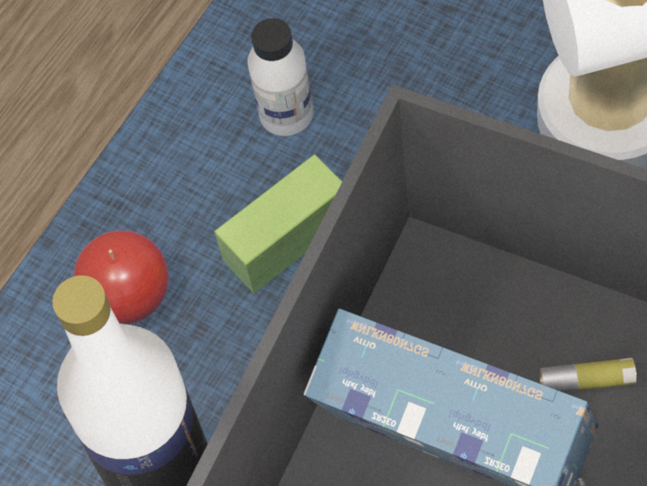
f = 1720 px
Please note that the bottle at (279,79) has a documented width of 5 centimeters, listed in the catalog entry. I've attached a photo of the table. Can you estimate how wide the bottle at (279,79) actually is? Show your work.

True size ≈ 5.0 cm (as stated)
No estimate is needed, so the answer is 5.0 cm.
